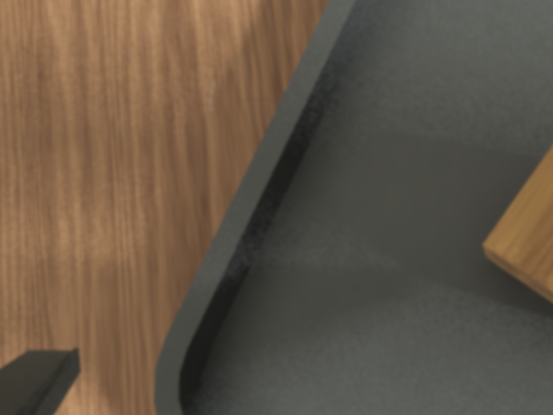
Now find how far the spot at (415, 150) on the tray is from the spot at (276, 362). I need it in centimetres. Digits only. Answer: 6.3
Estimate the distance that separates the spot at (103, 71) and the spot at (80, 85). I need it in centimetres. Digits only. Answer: 0.8
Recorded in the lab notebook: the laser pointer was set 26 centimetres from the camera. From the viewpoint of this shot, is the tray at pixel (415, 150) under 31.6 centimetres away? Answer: yes
